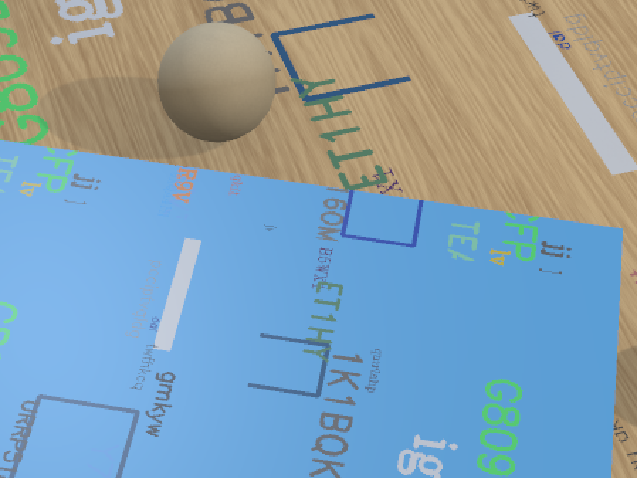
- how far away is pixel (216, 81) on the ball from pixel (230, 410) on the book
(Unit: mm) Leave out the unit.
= 136
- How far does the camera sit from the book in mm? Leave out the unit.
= 463
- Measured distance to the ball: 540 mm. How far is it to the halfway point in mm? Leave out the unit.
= 270
